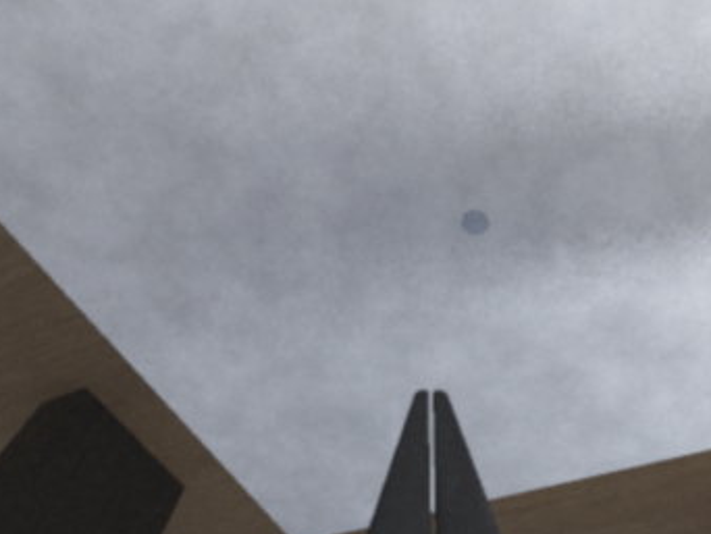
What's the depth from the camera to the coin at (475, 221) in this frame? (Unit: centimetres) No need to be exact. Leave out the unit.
46
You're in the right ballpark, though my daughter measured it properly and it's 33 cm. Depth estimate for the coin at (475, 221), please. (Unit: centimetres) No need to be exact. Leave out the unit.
33
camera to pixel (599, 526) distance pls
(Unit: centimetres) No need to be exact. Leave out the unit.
130
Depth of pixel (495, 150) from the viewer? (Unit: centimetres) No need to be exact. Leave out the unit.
31
